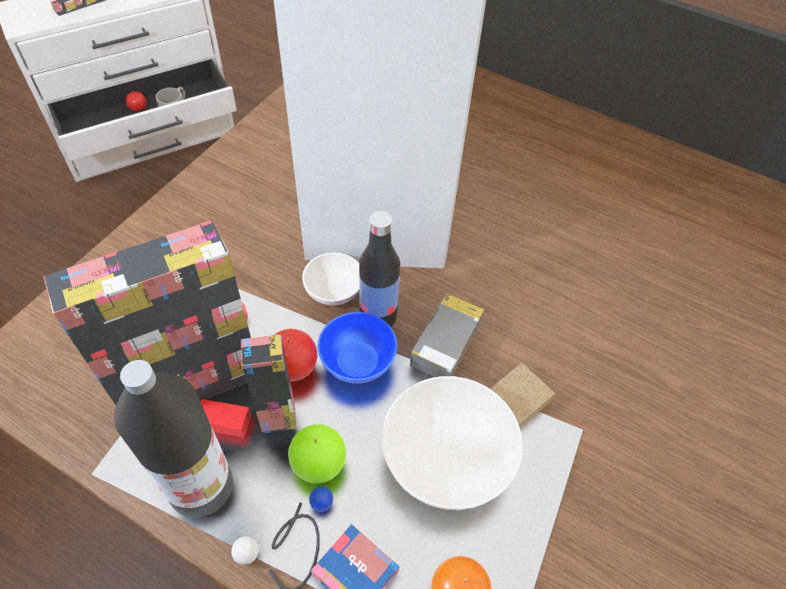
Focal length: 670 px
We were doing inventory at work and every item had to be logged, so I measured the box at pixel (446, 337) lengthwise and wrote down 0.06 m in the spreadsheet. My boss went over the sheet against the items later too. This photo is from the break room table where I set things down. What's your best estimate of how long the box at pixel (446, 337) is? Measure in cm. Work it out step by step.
Physical span ≈ 6.0 cm (from the question)
No estimate is needed, so the answer is 6.0 cm.
